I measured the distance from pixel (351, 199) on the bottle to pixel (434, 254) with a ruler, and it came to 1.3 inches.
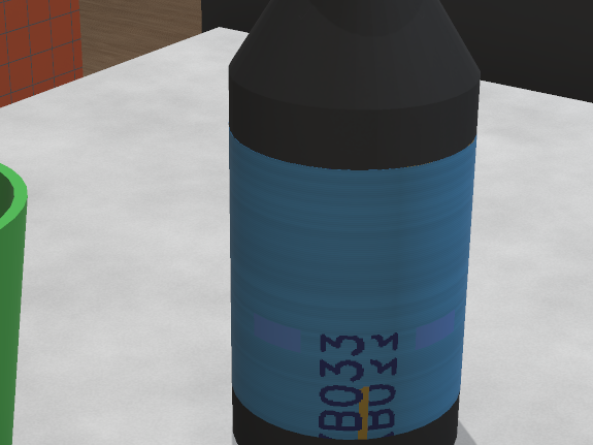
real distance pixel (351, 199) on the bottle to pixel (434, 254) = 1.3 inches.
